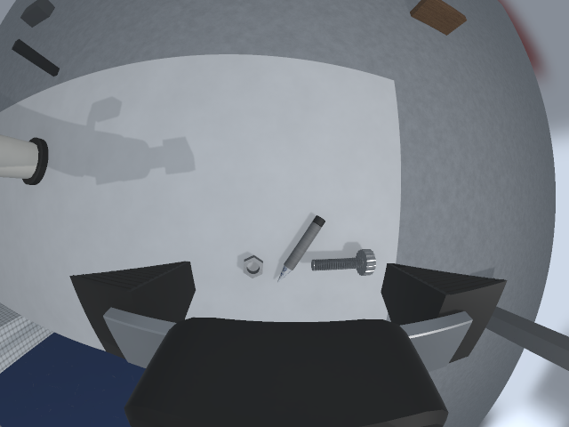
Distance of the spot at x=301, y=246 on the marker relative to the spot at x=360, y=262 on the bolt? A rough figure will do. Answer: About 9 cm
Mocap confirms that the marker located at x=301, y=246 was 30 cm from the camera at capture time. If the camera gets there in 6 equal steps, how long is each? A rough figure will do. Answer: 5 cm
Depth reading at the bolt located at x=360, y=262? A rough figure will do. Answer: About 30 cm
